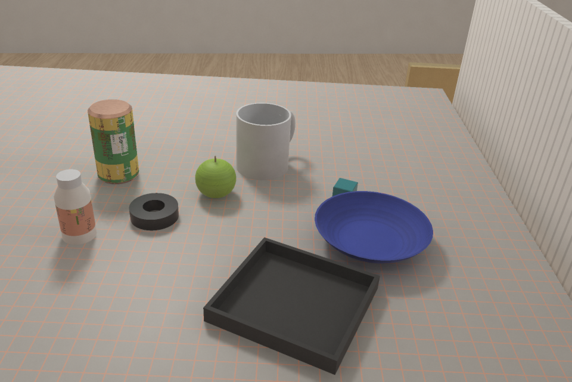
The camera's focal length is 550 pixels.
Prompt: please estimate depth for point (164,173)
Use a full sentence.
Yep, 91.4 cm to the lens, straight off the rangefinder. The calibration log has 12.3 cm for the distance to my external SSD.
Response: Measured from the camera, point (164,173) is 91.4 cm away.

